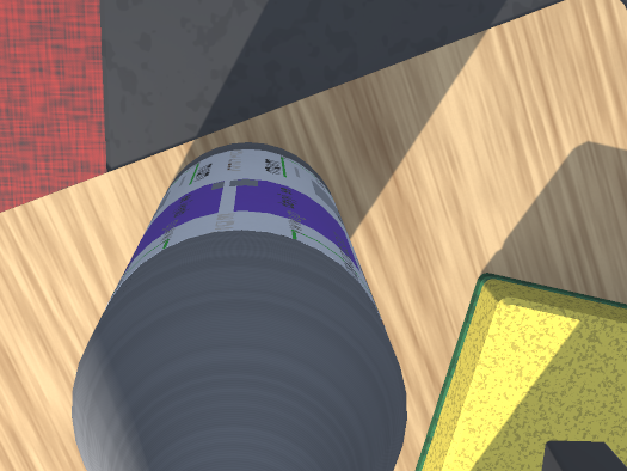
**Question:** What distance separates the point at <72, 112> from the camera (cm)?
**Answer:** about 92.6 cm

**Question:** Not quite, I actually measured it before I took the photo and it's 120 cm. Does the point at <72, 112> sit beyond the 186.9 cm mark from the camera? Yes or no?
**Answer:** no

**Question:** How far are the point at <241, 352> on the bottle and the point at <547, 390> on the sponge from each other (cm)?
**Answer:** about 22.9 cm

